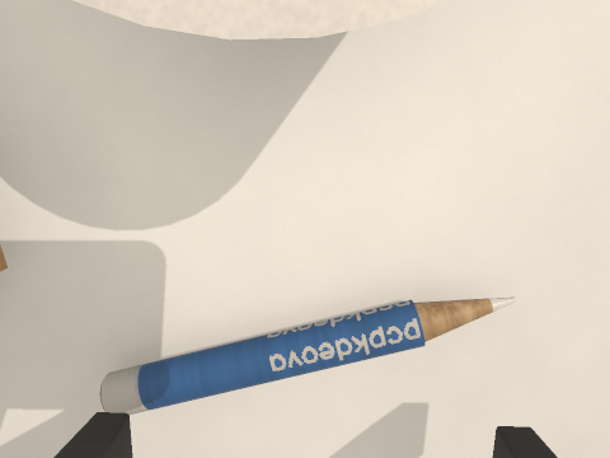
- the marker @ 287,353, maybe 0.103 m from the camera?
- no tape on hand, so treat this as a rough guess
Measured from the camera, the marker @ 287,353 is 0.118 m away.
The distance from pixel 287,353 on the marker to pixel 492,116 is 0.08 m.
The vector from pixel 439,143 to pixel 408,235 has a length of 0.026 m.
